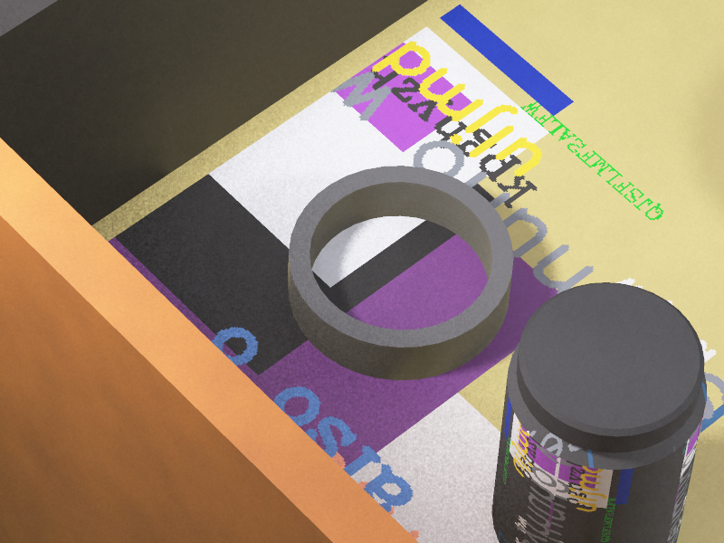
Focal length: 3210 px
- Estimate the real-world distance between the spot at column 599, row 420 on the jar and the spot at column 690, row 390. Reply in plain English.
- Close to 3.7 cm.
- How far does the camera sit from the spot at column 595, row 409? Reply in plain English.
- I'd estimate 117.7 cm.
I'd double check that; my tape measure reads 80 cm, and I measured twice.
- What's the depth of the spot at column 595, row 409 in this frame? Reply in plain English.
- Depth: 80 cm.
